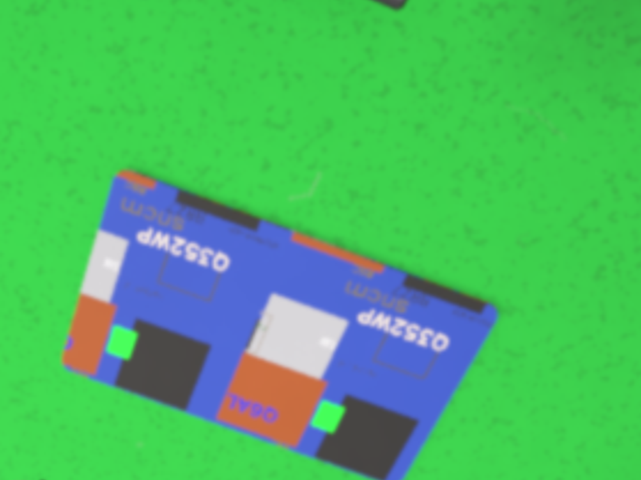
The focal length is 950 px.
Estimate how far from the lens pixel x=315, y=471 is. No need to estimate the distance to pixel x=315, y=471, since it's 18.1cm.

18.1cm

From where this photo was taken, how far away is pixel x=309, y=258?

16cm

